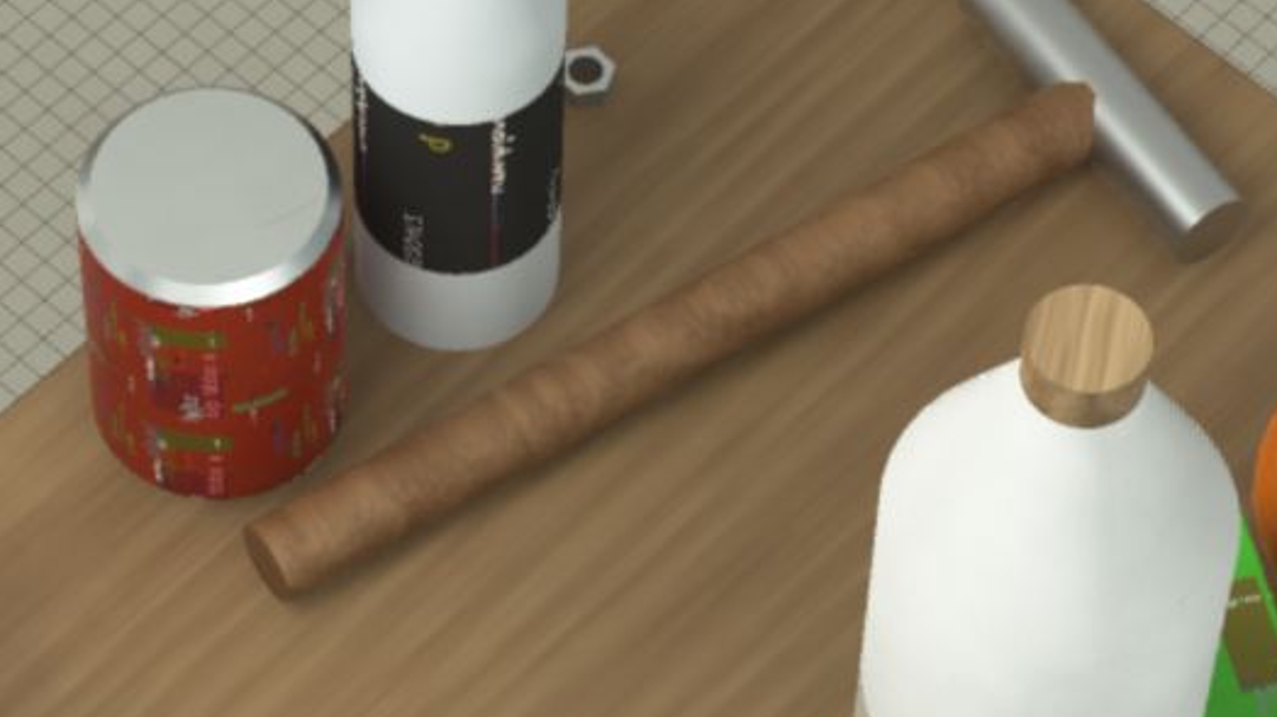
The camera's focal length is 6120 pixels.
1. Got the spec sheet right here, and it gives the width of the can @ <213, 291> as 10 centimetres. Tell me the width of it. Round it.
10 centimetres.
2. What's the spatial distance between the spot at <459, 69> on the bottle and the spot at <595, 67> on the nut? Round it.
~24 centimetres.
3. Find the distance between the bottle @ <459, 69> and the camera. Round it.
~232 centimetres.
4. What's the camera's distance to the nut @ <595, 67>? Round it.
~255 centimetres.
